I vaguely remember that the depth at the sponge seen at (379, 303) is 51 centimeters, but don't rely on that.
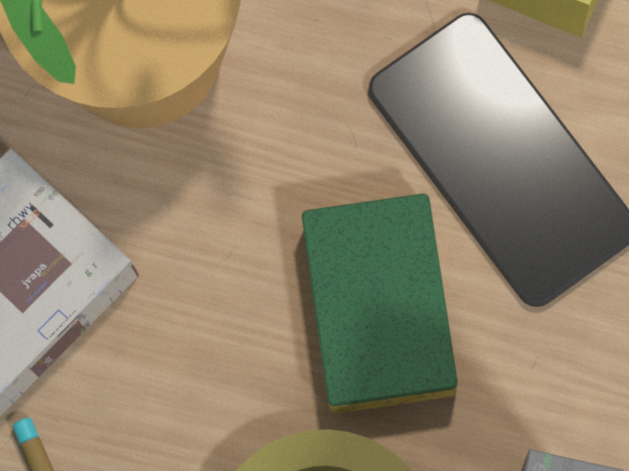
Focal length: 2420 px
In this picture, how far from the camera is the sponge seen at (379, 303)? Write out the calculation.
True size ≈ 10.1 cm
Endpoints: (365, 202), (394, 404)
Size in the image = sqrt((394 - 365)^2 + (404 - 202)^2) = 204 px
Depth = focal length * true size / size in the image = 2420 * 10.1 / 204 = 119.8 cm
